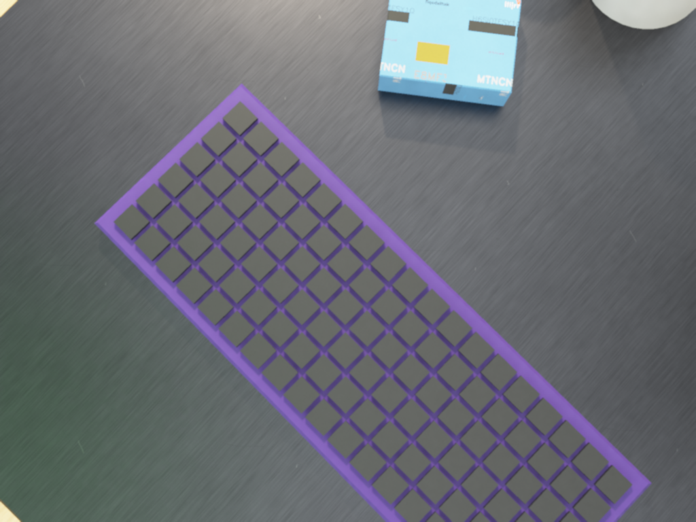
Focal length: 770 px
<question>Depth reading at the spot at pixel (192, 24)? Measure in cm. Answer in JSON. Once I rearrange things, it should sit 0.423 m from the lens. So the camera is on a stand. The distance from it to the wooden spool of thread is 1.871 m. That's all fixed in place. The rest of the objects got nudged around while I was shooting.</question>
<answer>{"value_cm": 51.8}</answer>
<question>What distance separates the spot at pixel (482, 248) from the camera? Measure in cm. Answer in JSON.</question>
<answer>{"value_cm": 49.9}</answer>
